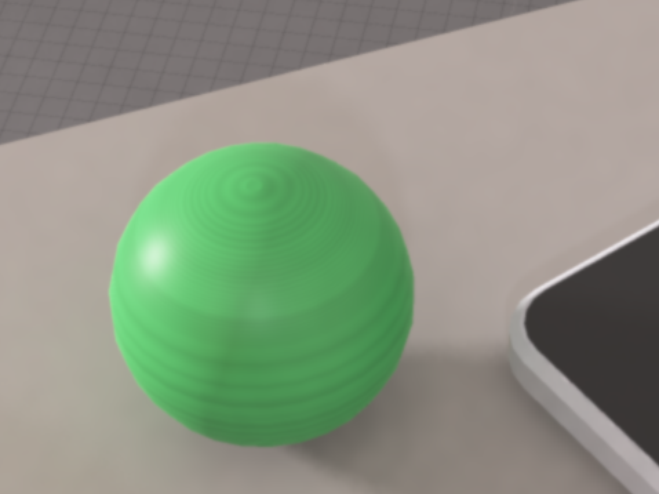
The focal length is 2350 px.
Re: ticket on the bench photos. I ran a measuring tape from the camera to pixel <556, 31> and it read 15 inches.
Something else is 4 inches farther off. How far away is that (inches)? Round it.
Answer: 19 inches
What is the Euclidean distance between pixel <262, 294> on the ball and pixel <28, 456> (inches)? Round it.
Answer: 2 inches
